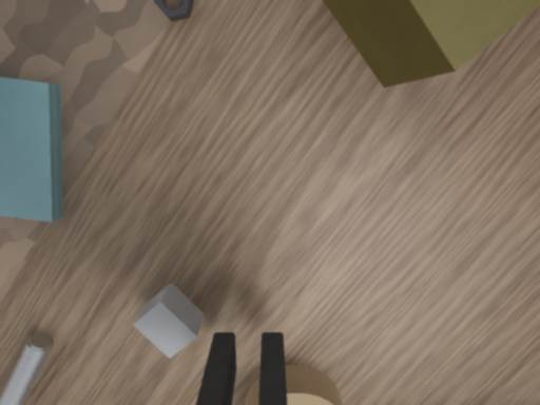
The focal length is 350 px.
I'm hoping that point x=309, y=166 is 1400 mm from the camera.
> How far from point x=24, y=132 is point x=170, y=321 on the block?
99 mm.
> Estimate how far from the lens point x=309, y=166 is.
155 mm.
